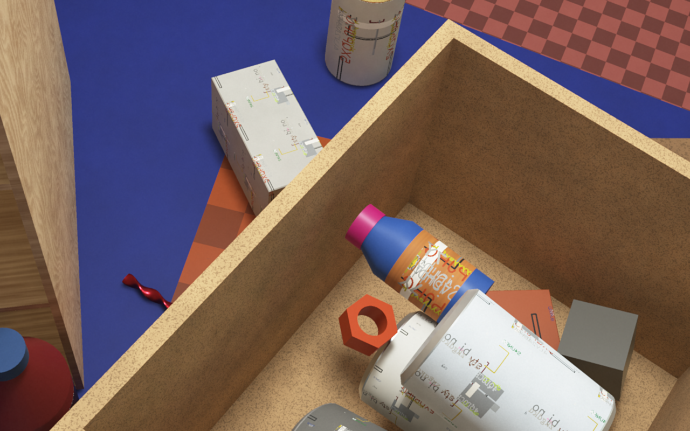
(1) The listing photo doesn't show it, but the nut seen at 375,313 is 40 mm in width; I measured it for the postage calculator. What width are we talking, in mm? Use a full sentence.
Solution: For the nut seen at 375,313, the width is 40 mm.
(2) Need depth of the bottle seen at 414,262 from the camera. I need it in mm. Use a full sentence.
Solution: The depth of the bottle seen at 414,262 is 665 mm.
